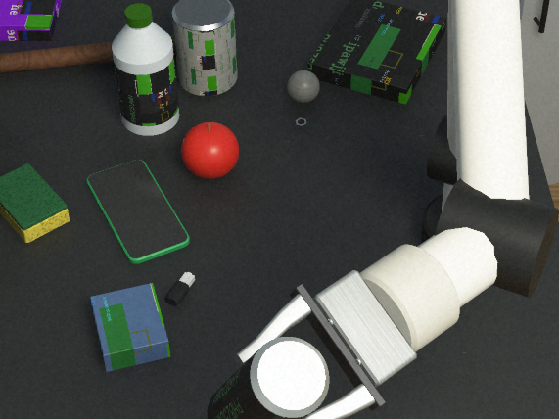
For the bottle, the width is 0.07 m.
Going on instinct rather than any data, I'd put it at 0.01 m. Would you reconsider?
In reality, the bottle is 0.07 m wide.
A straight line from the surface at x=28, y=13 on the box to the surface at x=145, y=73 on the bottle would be 0.28 m long.
